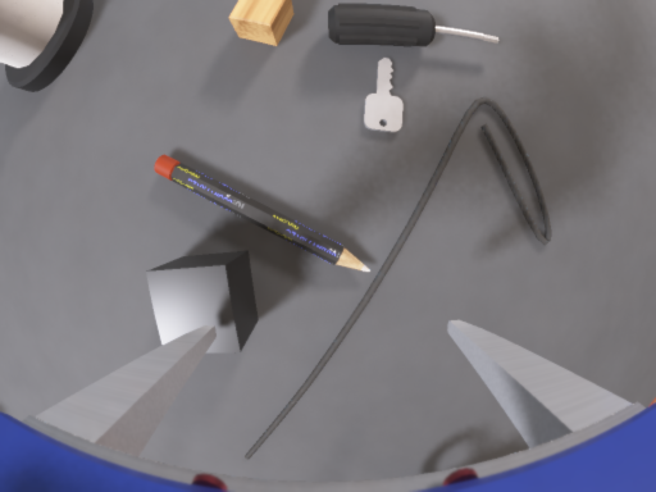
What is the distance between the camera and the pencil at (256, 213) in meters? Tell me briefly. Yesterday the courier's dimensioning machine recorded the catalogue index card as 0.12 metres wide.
Looks like 0.143 metres.
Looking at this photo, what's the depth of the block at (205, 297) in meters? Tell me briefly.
It's 0.119 metres away.
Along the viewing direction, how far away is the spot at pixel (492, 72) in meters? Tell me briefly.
The spot at pixel (492, 72) sits about 0.142 metres away.
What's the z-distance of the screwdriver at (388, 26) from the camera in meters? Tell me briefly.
Its depth is about 0.12 metres.
